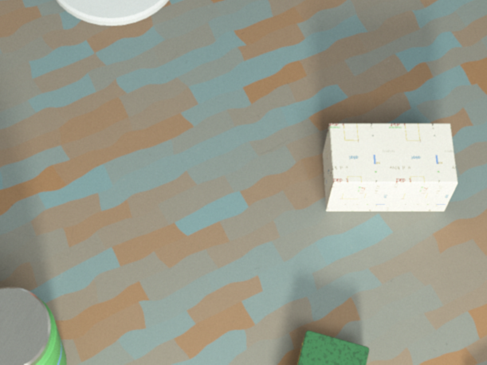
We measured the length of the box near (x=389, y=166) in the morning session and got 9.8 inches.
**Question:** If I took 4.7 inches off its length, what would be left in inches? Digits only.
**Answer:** 5.1

